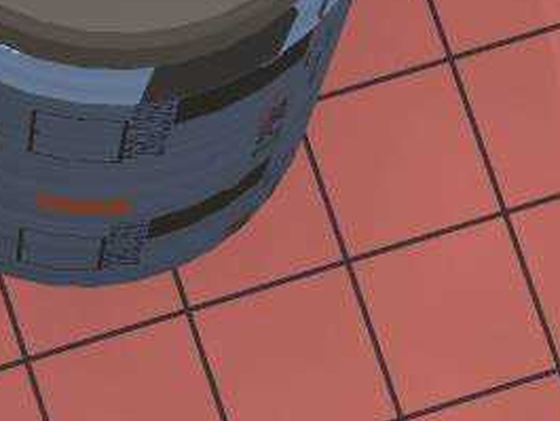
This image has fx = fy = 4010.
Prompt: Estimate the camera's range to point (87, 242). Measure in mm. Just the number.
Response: 697

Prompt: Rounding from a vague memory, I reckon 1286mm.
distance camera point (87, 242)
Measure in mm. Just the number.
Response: 697

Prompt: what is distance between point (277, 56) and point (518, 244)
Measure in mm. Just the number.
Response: 144

